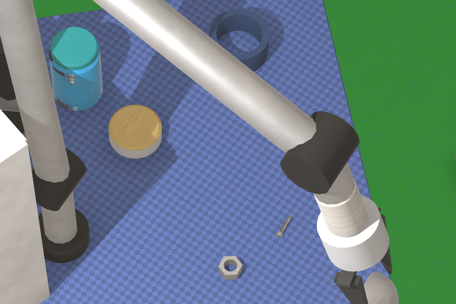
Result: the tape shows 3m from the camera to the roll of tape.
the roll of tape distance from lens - 3m.
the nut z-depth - 2.8m.
